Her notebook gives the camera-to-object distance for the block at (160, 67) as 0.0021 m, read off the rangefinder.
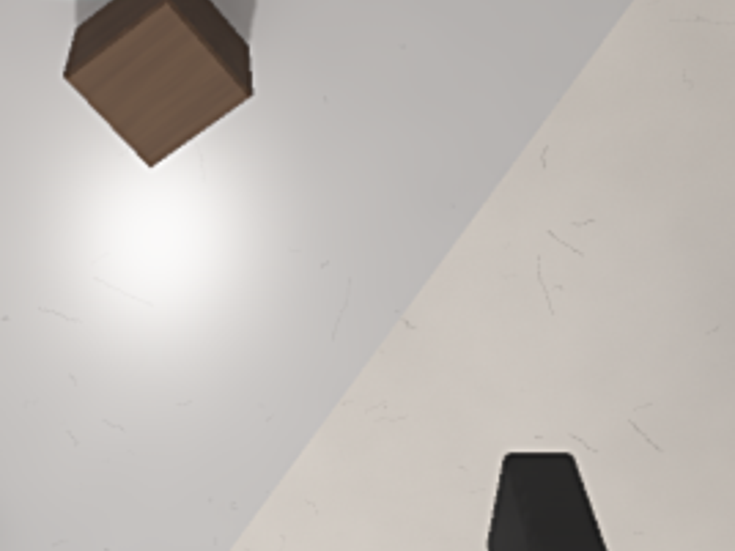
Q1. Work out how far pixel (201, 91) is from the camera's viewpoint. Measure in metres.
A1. about 0.236 m

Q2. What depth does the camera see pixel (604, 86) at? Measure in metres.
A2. about 0.281 m

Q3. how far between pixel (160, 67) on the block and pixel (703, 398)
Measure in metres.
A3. about 0.193 m

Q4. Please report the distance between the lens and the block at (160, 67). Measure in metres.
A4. 0.0021 m can't be right. It looks like about 0.231 m.

